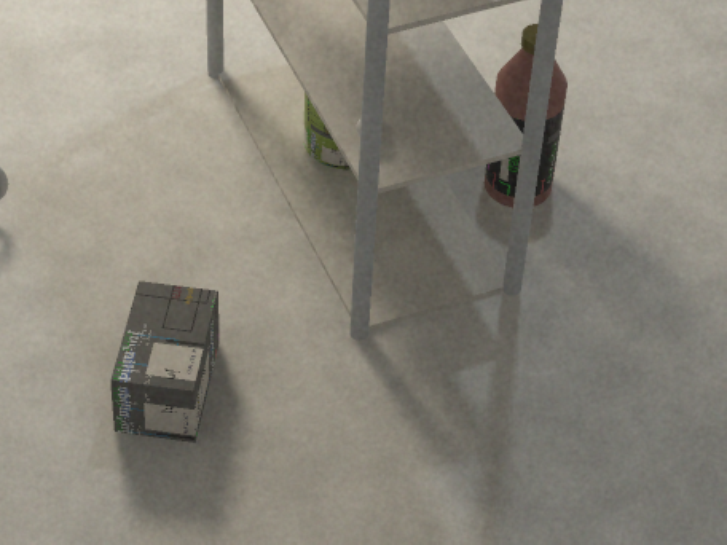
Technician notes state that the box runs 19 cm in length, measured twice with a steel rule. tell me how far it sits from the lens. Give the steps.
True size ≈ 19.0 cm, as given
Endpoints: (147, 435), (182, 288)
Apparent size = sqrt((182 - 147)^2 + (435 - 288)^2) = 151 px
Focal length ≈ 1920 px
Distance = focal length * true size / apparent size = 1920 * 19.0 / 151 = 241.6 cm
